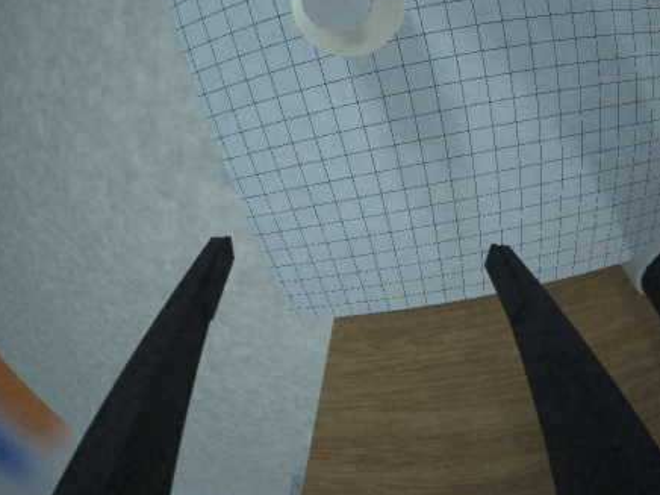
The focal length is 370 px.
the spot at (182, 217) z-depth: 1199 millimetres
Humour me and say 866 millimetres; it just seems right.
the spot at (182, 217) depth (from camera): 1199 millimetres
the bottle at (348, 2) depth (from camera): 127 millimetres
